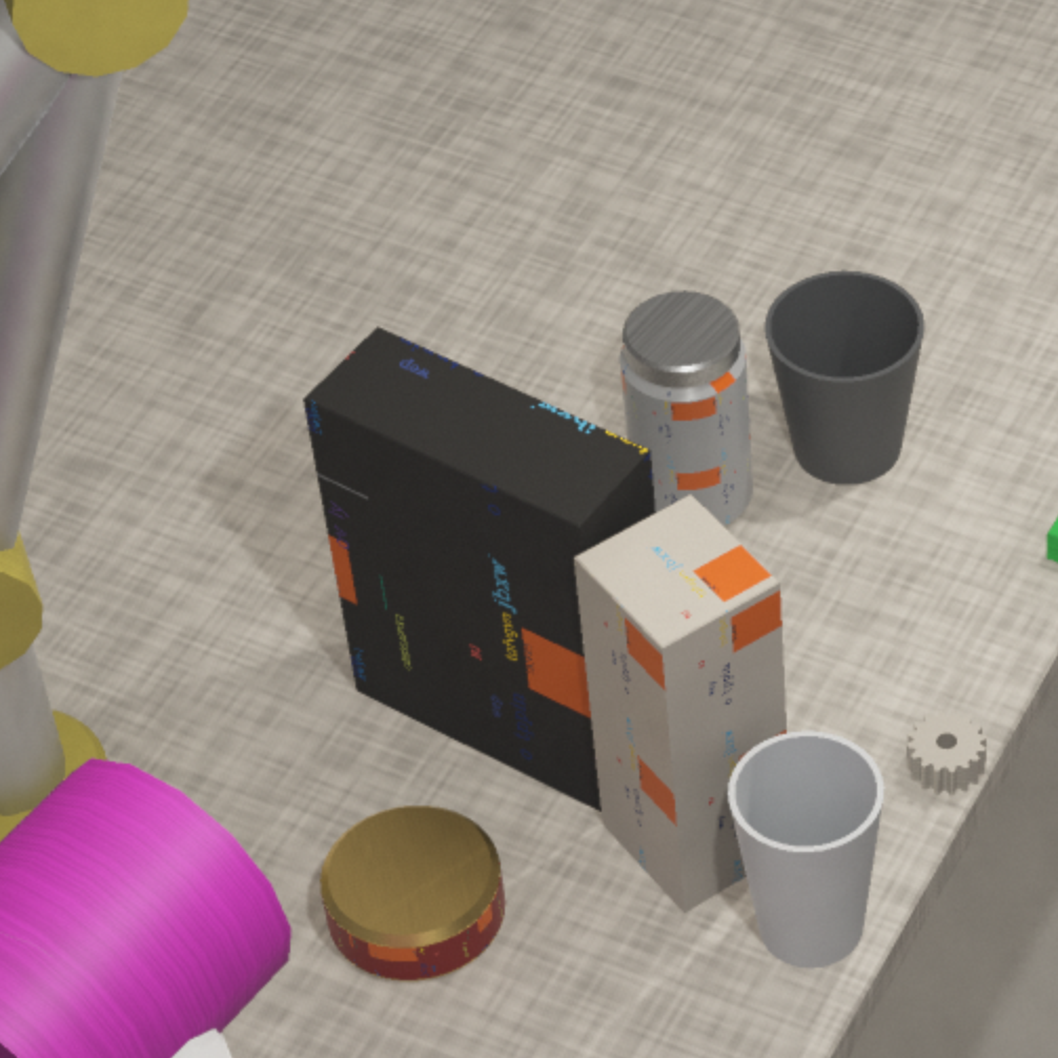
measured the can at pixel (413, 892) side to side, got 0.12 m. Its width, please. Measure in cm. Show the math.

Real span ≈ 12.0 cm (from the question)
So the width is 12.0 cm.
